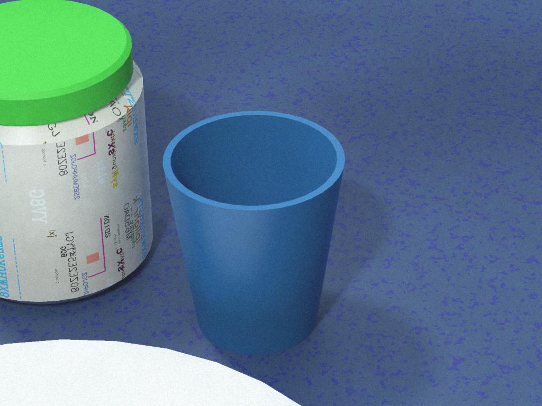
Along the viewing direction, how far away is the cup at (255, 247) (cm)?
approximately 62 cm
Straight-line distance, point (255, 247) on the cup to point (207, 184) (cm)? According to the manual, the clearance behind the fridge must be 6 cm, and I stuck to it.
approximately 6 cm
